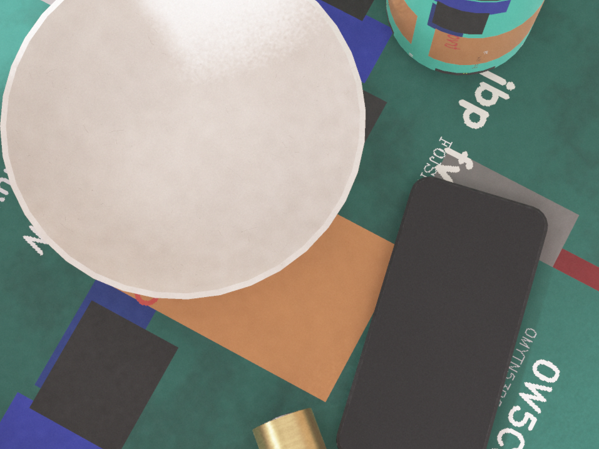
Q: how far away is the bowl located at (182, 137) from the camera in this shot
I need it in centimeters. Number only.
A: 75.9
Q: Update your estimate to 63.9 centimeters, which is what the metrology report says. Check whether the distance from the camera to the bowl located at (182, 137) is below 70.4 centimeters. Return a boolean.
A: True
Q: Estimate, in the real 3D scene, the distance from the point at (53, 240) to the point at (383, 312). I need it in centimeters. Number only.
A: 15.2
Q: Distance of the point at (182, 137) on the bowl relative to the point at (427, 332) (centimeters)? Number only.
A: 14.6
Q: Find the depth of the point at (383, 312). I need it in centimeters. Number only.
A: 61.8
